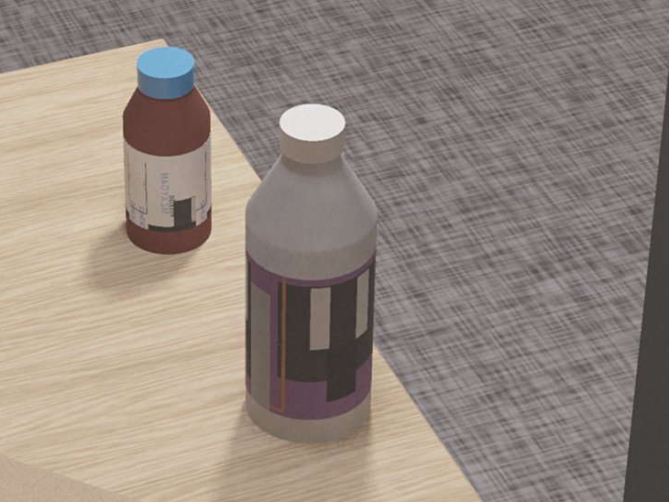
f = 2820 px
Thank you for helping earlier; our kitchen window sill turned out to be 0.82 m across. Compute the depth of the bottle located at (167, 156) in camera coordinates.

1.47 m

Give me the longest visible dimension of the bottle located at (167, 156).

0.11 m

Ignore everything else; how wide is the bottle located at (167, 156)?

0.05 m

